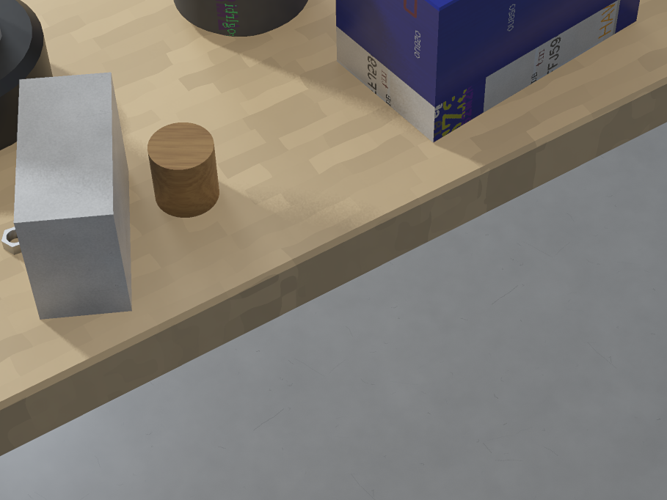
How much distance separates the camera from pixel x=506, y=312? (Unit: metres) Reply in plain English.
The distance between the lens and pixel x=506, y=312 is 1.575 meters.
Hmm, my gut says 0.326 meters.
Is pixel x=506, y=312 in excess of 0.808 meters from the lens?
yep
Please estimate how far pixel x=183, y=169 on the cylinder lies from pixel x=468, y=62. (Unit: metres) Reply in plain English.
Going straight from pixel x=183, y=169 on the cylinder to pixel x=468, y=62 covers 0.123 meters.
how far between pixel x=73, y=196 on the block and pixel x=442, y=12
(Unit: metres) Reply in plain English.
The 3D distance between pixel x=73, y=196 on the block and pixel x=442, y=12 comes to 0.156 meters.
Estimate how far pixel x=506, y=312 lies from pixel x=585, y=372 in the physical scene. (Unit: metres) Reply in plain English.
Measured in 3D, the distance from pixel x=585, y=372 to pixel x=506, y=312 is 0.107 meters.
